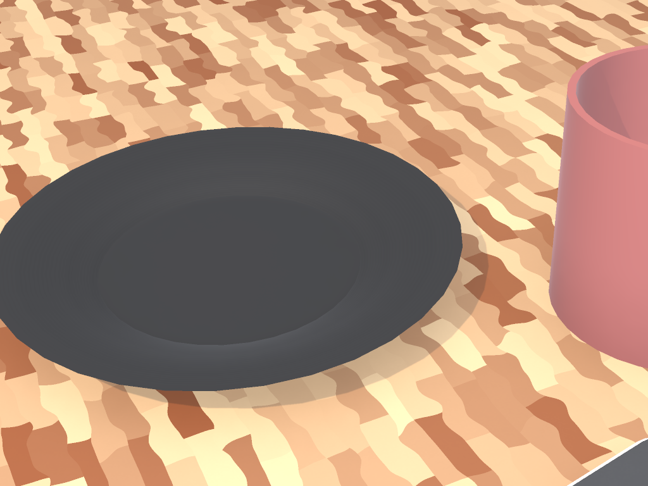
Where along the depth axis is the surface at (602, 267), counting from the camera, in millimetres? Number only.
375

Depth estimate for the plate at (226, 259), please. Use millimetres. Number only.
443

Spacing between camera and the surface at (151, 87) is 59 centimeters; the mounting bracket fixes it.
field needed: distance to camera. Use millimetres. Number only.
590

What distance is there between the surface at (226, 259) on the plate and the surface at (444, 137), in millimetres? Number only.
144

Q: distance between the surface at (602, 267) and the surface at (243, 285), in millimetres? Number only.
137

